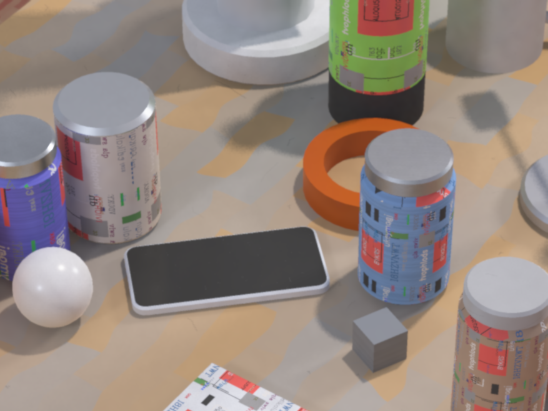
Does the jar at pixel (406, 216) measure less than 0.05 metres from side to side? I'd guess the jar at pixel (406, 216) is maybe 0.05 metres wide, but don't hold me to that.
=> No.
